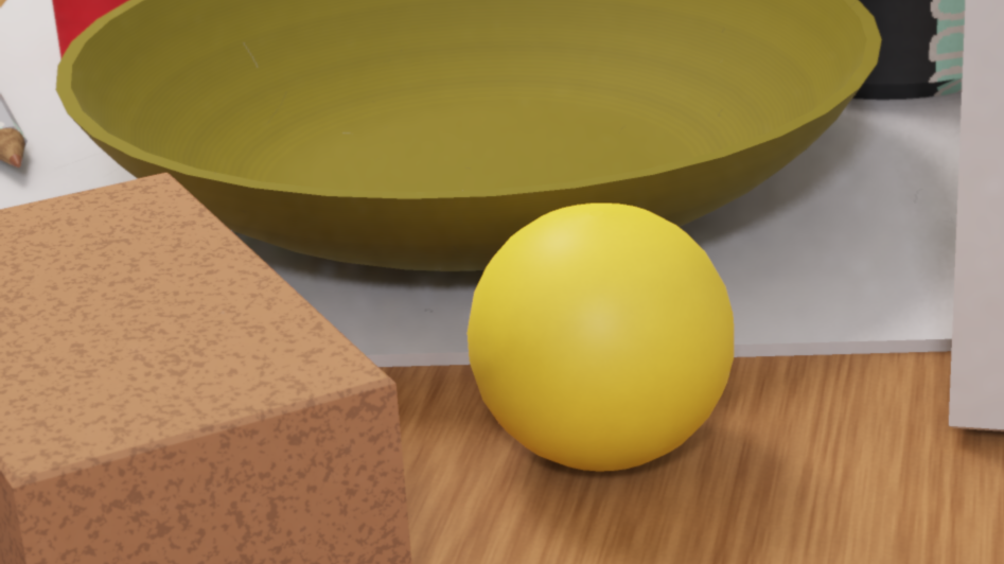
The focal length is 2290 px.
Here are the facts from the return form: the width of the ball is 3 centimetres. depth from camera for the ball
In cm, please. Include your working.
Actual size = 3.0 cm (your figure)
Edges: (468, 337), (734, 337)
Size in pixels = 734 - 468 = 266 px
Depth = focal length * actual size / size in pixels = 2290 * 3.0 / 266 = 25.8 cm
